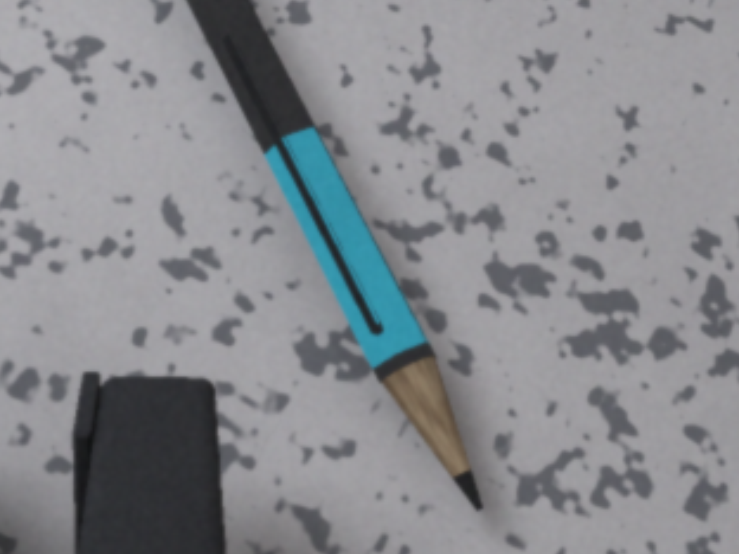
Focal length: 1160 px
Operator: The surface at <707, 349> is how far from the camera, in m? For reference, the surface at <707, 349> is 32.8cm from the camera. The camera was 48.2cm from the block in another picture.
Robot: 0.328
